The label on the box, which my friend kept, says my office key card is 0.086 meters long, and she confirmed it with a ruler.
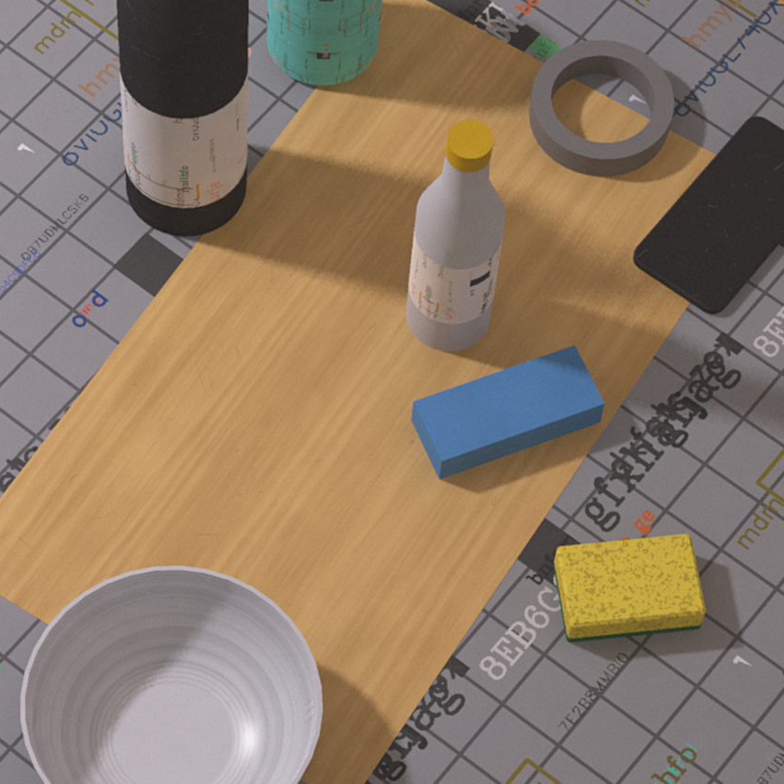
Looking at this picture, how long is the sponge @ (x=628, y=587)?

0.1 meters.

